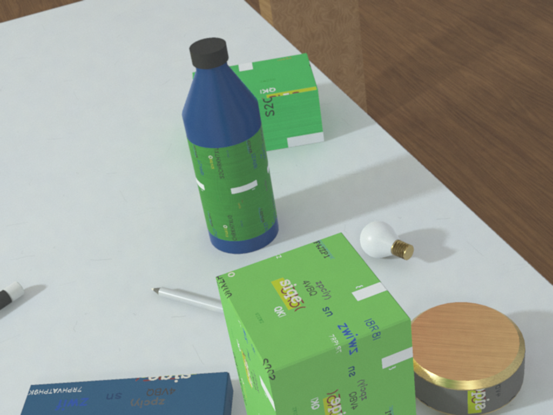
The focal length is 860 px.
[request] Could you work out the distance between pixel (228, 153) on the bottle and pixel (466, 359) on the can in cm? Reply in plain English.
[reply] 25.5 cm
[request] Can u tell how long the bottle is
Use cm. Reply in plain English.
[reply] Around 19.4 cm, longest side.
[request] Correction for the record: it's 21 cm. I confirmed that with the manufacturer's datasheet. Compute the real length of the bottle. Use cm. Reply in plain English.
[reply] 21 cm end to end.
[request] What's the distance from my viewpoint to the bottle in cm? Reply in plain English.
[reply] It's 76.7 cm away.
